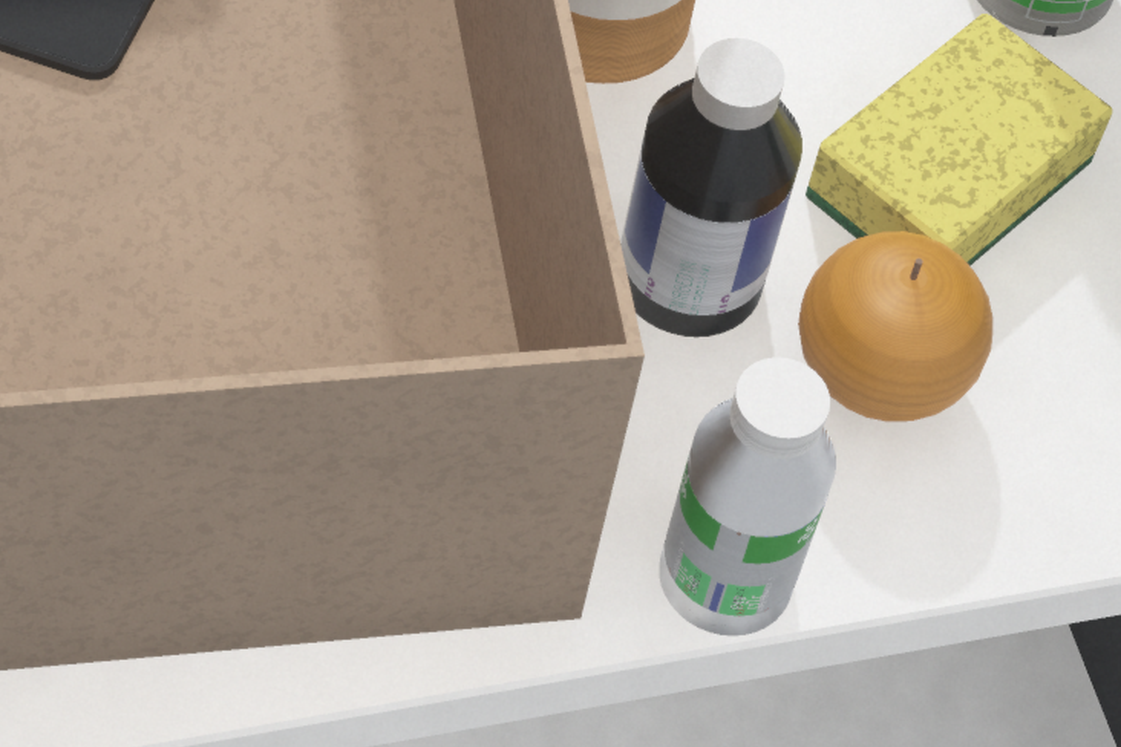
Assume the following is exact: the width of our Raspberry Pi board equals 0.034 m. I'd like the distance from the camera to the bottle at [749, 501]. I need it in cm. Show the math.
True size ≈ 4.6 cm
Edge pixels: (683, 473), (818, 518)
Size in pixels = √((818 - 683)² + (518 - 473)²) = 142 px
Focal length ≈ 2900 px
Distance = focal length × true size / size in pixels = 2900 × 4.6 / 142 = 93.9 cm
